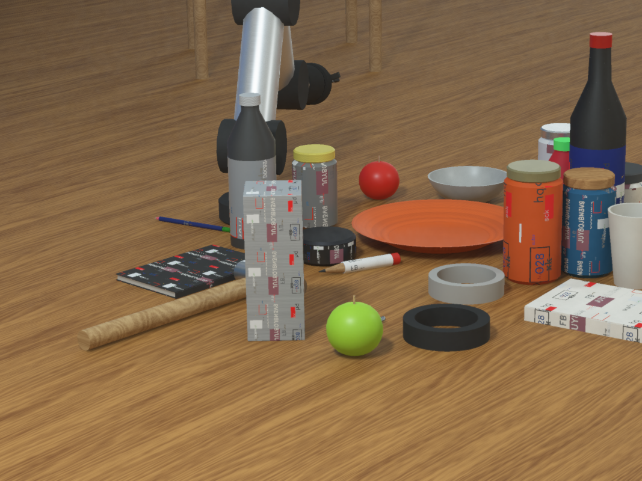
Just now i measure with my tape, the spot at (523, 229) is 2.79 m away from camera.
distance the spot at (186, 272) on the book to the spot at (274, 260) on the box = 0.39 m
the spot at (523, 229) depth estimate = 2.79 m
